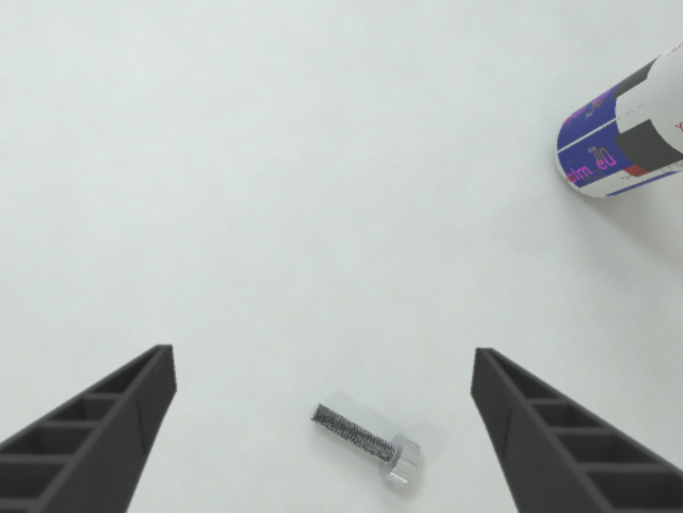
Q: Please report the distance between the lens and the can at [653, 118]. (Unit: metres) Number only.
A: 0.232
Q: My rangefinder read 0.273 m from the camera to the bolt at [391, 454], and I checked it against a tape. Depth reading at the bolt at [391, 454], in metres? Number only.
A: 0.273
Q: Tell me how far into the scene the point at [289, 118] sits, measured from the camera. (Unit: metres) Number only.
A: 0.306
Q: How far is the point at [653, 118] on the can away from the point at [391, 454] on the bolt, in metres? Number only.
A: 0.21
